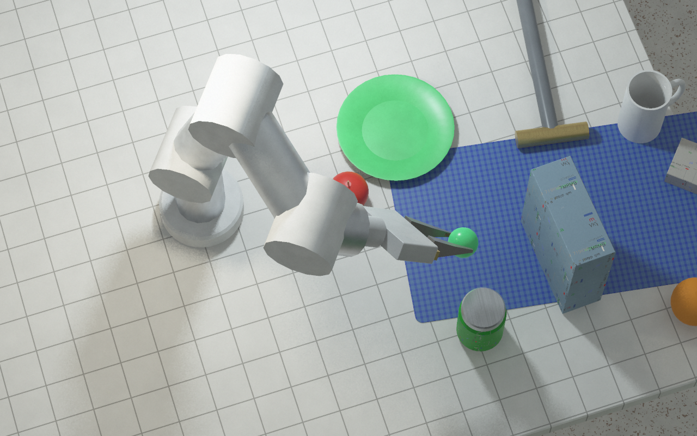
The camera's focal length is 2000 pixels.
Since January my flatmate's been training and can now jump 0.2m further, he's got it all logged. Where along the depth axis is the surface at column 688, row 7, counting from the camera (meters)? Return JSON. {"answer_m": 3.84}
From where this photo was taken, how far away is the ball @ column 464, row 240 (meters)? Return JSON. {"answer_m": 2.77}
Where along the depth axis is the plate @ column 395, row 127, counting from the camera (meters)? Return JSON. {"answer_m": 3.06}
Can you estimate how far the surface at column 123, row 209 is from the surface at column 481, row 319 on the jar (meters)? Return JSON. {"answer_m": 0.58}
